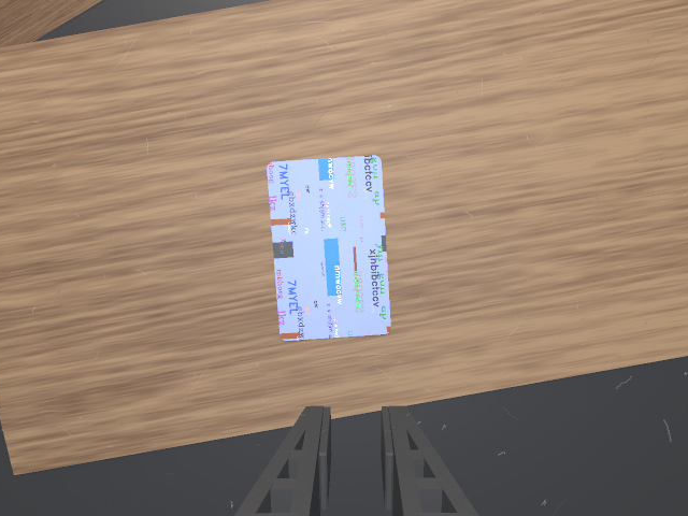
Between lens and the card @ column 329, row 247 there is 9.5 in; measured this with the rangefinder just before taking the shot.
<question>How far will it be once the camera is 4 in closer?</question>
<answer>5.5 in.</answer>
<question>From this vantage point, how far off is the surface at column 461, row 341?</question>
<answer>9.7 in.</answer>
